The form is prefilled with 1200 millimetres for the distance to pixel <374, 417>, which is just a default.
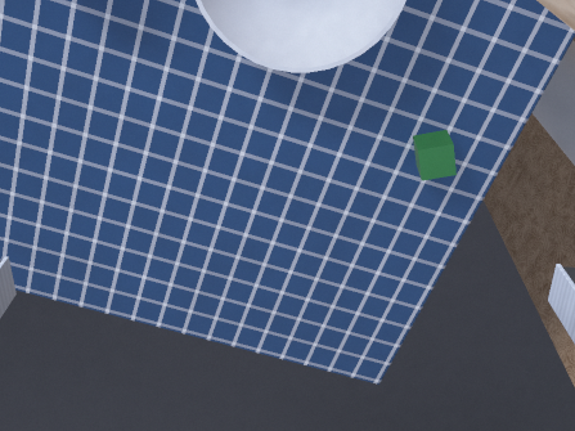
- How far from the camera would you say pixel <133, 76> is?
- 444 millimetres
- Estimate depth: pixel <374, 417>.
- 1682 millimetres
